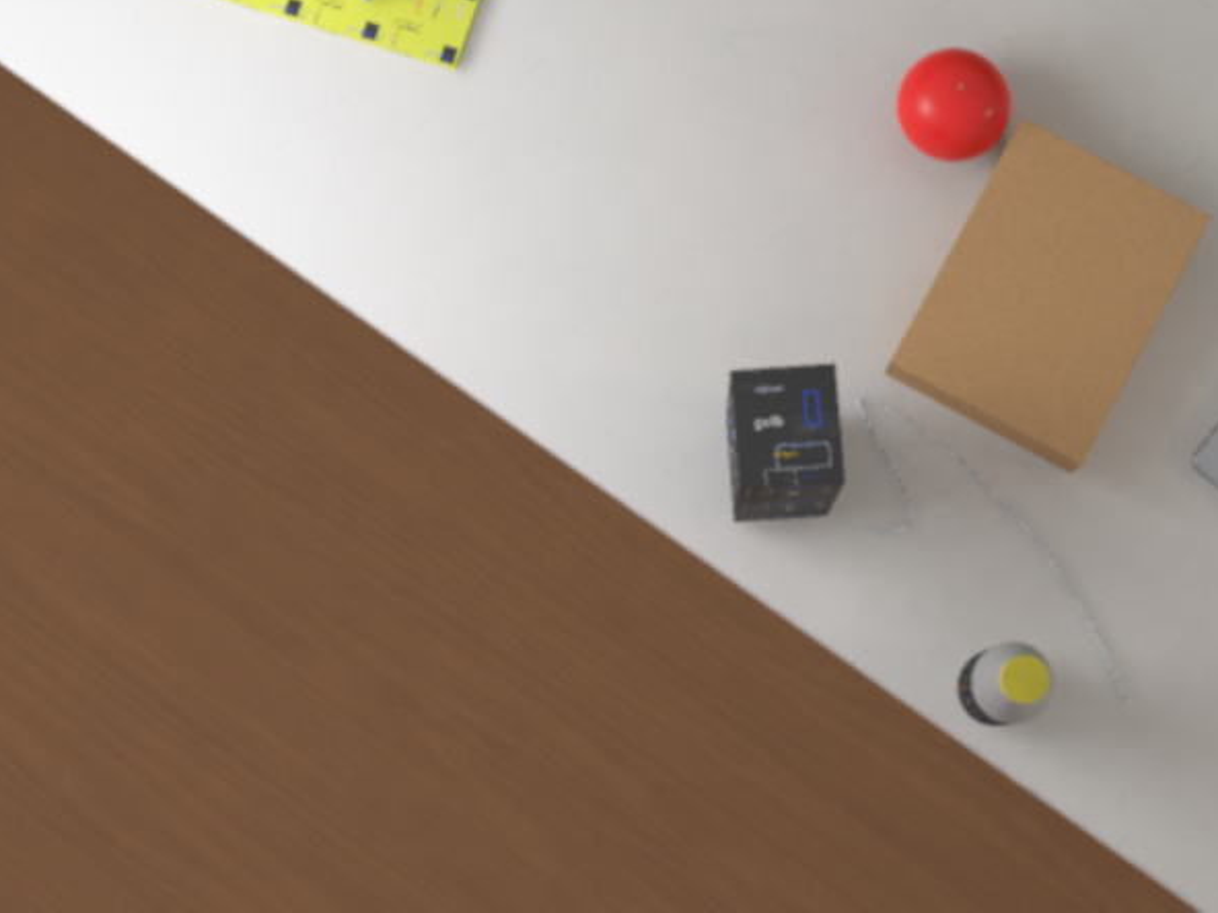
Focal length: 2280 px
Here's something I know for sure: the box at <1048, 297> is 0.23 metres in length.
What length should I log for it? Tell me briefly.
The true length of the box at <1048, 297>, not its pixel size, is 0.23 metres.
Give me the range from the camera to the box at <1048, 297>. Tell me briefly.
The box at <1048, 297> has a depth from the camera of 1.77 metres.
